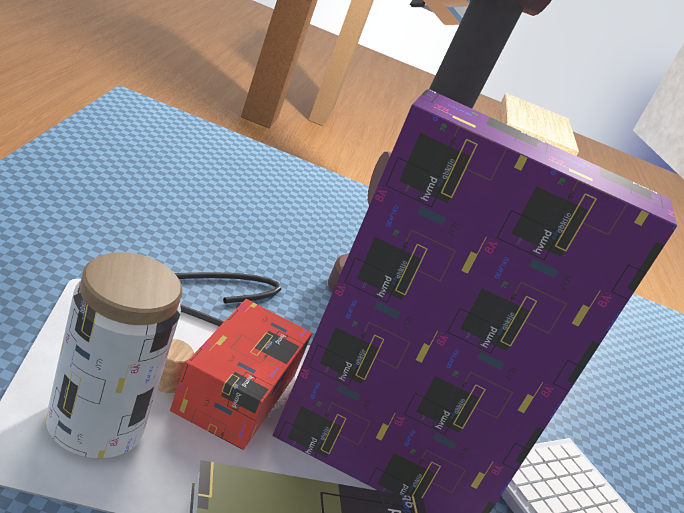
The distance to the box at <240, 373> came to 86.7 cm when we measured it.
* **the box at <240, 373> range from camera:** 86.7 cm
